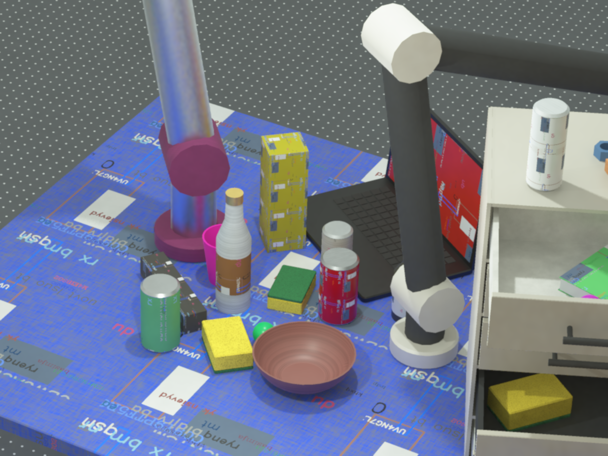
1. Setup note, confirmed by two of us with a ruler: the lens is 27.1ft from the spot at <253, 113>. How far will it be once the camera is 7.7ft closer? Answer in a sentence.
It works out to 19.4ft.
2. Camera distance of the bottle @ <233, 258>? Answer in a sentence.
The bottle @ <233, 258> is at a depth of 18ft.
